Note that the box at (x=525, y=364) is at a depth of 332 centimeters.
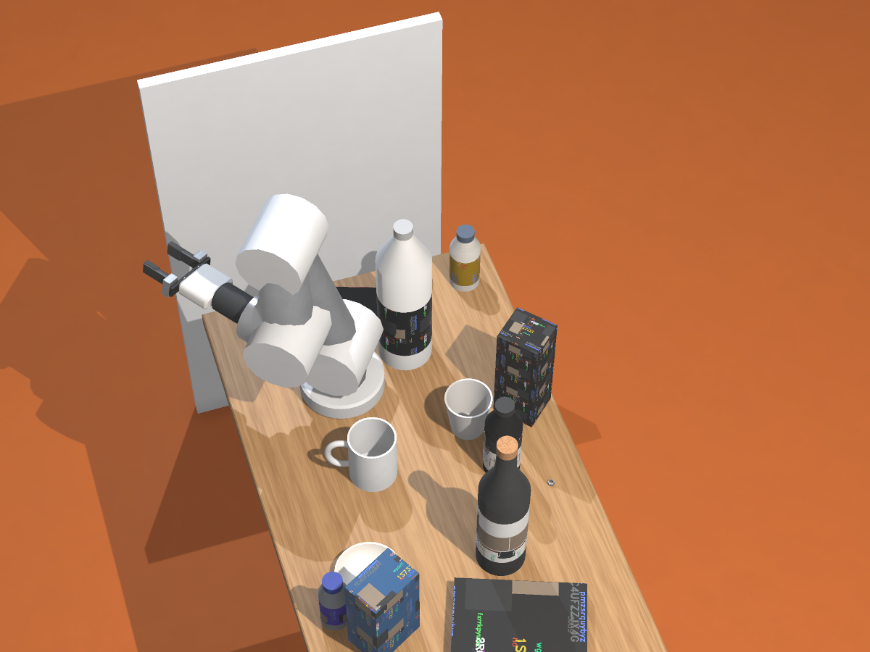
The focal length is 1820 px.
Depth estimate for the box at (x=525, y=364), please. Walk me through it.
Depth ~ 332.0 cm (as stated)
There's nothing to calculate: the depth is 332.0 cm.
